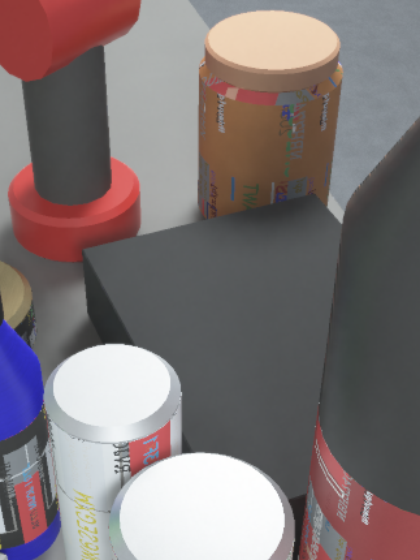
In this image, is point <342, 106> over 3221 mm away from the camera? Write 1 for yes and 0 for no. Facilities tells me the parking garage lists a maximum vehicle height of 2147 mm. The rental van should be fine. 0
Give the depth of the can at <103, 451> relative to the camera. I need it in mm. around 367 mm
